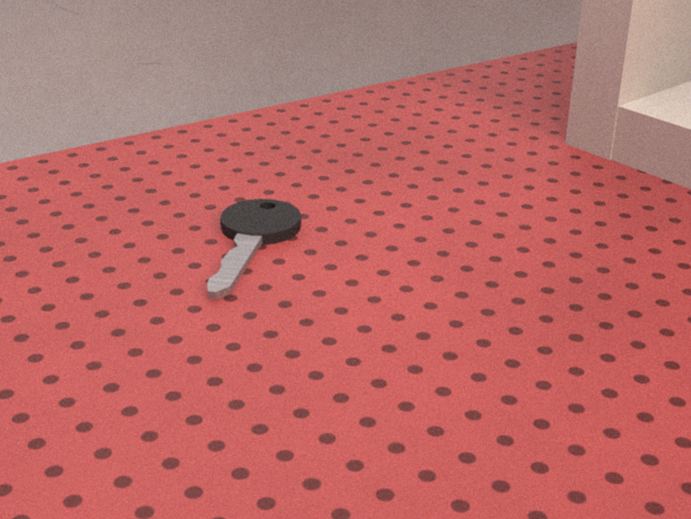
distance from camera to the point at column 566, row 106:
33 cm
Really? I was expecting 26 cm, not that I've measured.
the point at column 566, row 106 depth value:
33 cm
